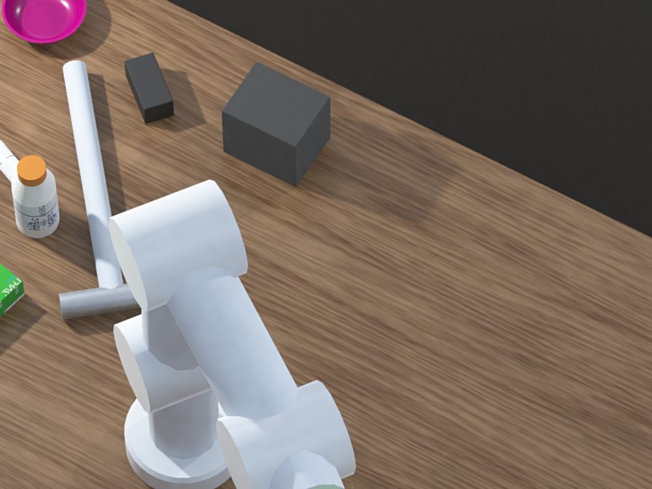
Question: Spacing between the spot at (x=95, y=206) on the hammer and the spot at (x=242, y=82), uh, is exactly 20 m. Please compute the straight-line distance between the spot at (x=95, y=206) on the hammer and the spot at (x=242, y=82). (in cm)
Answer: About 20 centimetres, going by the photo. Is 20 m a typo?

